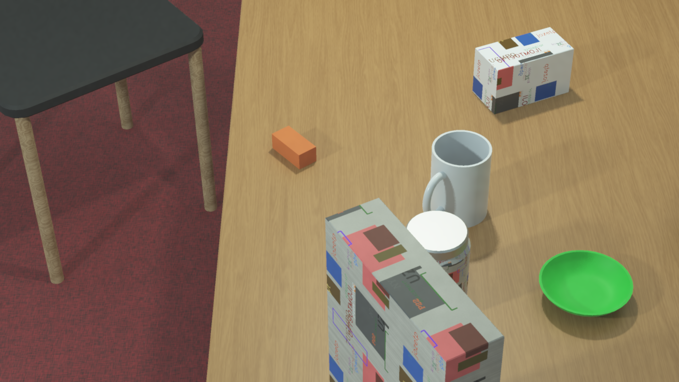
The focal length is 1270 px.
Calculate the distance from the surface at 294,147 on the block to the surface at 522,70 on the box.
33.8 cm

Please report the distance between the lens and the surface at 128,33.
254.8 cm

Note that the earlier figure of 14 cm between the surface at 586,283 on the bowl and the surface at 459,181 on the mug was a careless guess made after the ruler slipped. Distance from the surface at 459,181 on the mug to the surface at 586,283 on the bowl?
19.6 cm

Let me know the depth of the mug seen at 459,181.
155.6 cm

